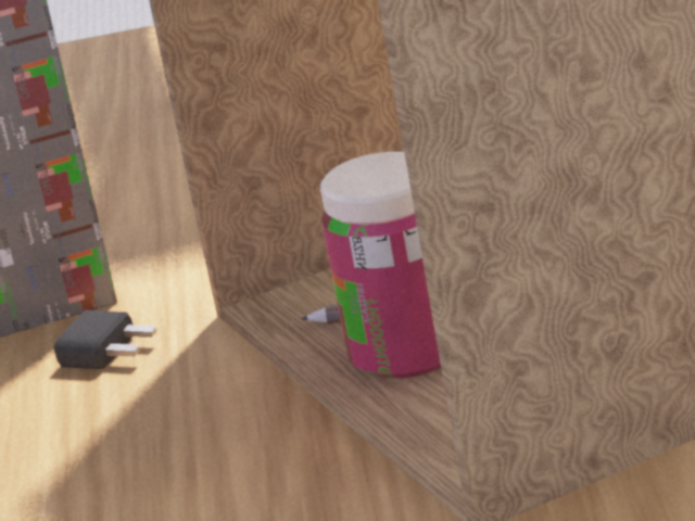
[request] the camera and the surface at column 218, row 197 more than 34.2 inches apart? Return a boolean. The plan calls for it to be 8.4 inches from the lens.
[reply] True
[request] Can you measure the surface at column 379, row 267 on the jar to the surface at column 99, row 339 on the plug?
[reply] 7.7 inches.
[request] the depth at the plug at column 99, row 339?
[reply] 52.1 inches.
